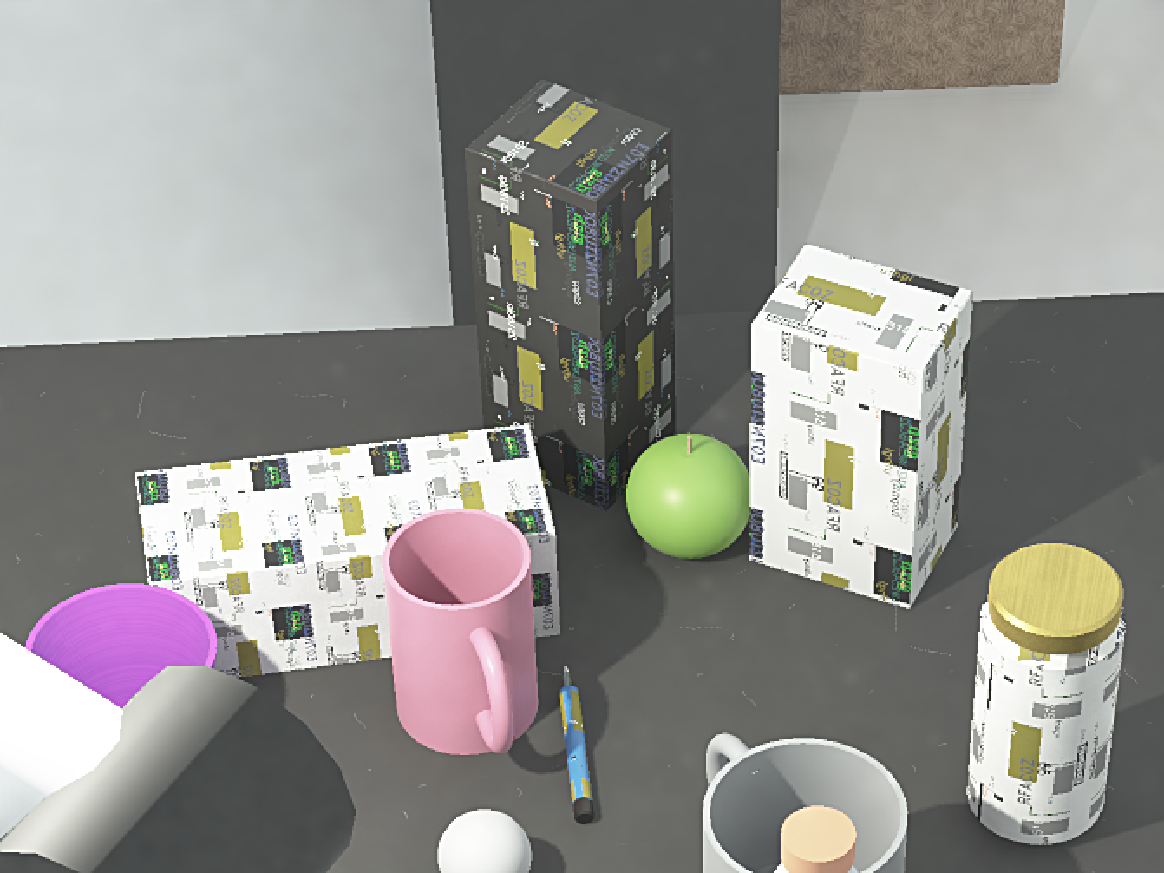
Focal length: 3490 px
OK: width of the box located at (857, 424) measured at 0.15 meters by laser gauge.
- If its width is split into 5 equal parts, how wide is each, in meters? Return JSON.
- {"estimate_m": 0.03}
